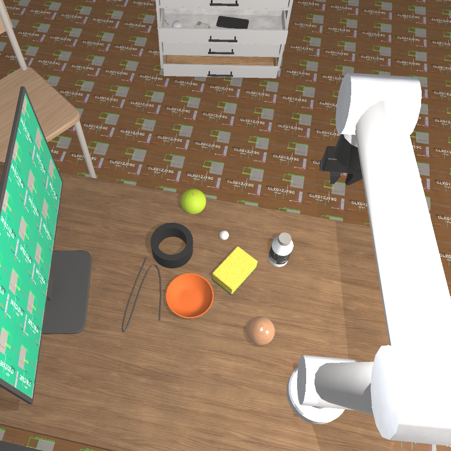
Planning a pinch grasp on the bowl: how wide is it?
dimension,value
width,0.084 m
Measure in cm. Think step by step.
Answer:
Real span = 8.4 cm (as stated)
So the width is 8.4 cm.
